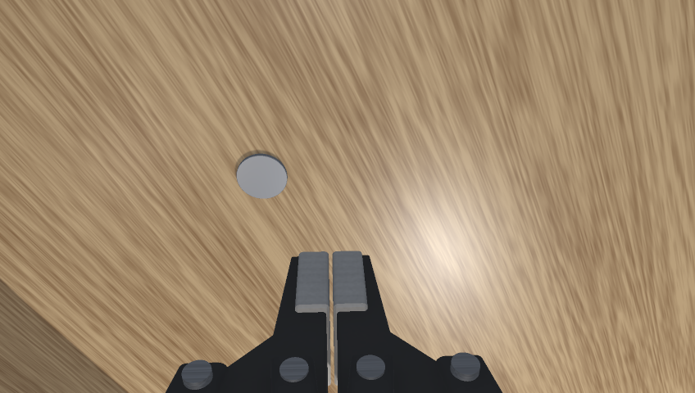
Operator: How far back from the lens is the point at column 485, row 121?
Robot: About 21.5 centimeters
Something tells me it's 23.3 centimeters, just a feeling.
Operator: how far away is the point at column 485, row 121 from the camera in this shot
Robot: About 21.5 centimeters
